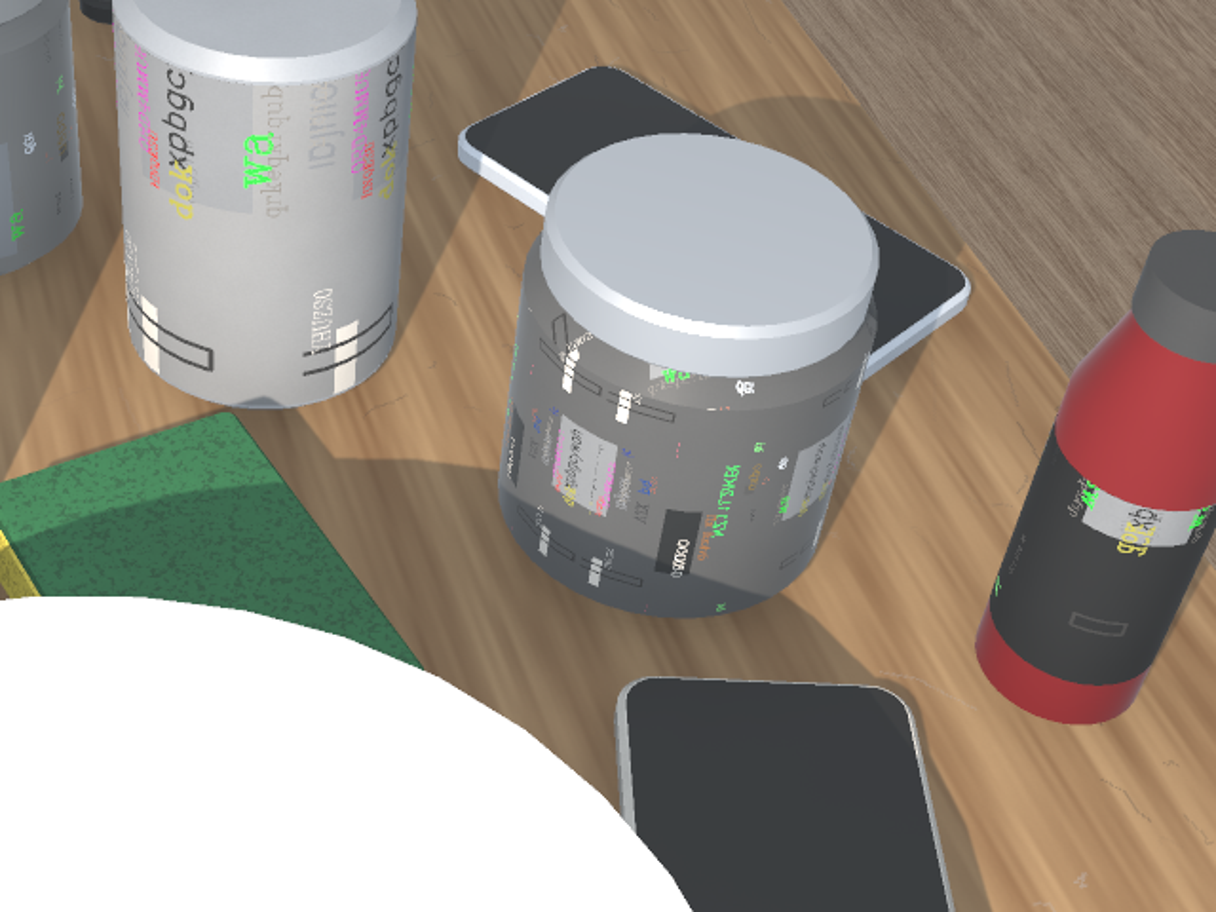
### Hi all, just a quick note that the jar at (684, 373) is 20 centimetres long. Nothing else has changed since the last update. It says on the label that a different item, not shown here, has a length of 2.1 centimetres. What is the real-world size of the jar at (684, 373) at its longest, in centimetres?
20

